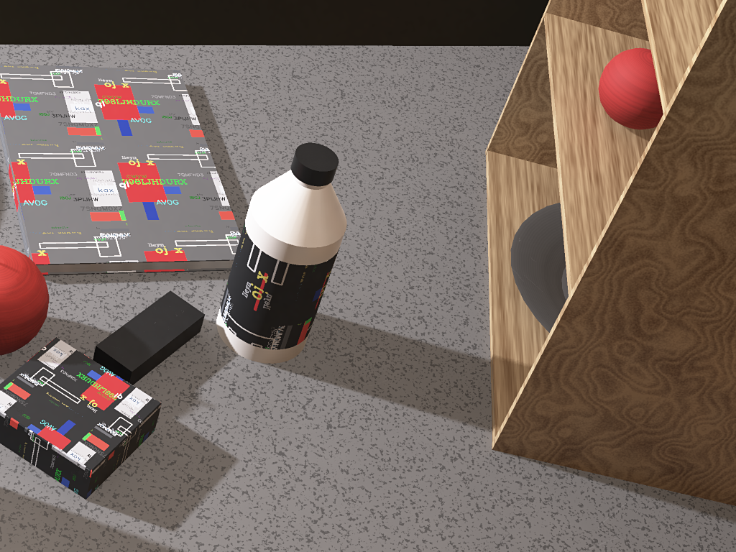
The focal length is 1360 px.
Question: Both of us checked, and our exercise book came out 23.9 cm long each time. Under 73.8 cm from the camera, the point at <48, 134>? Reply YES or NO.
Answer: NO

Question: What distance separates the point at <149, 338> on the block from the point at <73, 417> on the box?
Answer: approx 10.3 cm

